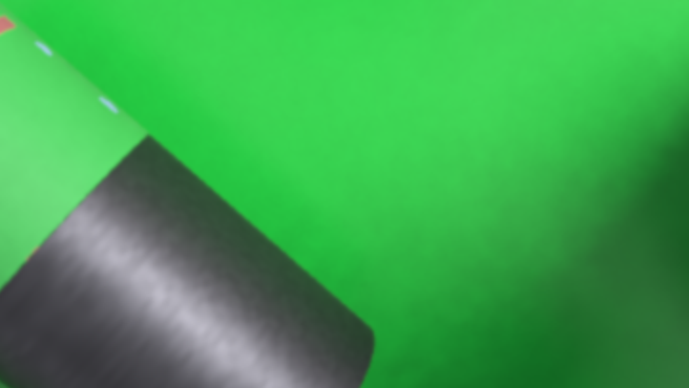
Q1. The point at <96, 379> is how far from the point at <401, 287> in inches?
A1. 1.8

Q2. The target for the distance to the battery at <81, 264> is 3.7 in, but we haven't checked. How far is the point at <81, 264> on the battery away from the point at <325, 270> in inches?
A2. 1.6

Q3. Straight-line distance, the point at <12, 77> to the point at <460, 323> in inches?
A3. 2.7

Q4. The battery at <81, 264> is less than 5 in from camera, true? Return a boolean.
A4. true

